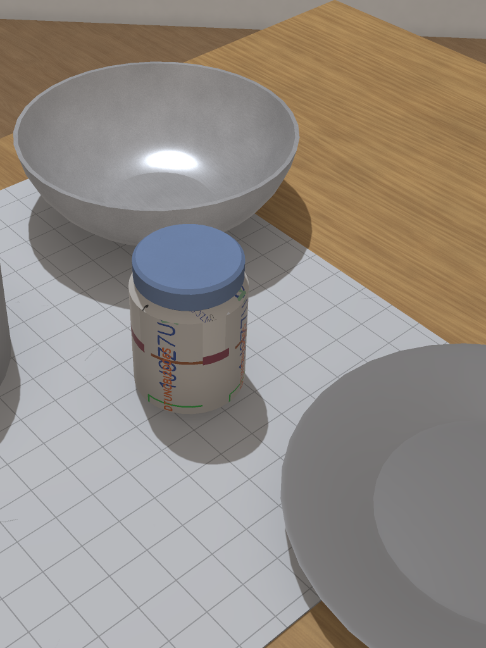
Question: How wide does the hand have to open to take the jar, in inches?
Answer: 2.5 inches

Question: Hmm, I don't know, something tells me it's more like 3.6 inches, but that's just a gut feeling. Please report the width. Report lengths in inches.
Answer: 2.5 inches

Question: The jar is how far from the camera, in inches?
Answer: 20.1 inches

